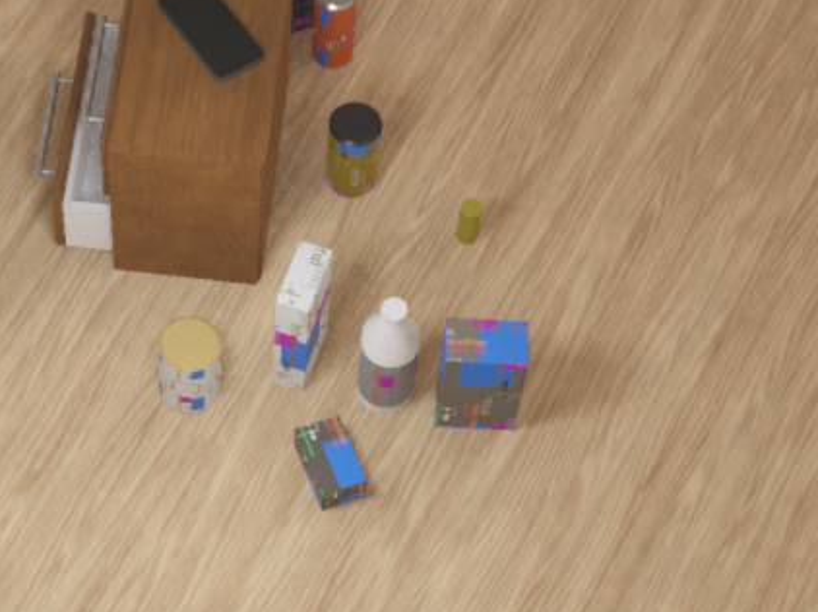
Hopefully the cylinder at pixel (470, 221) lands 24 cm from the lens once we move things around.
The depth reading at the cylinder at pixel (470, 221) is 334 cm.
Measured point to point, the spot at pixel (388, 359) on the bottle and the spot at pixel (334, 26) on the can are 50 cm apart.
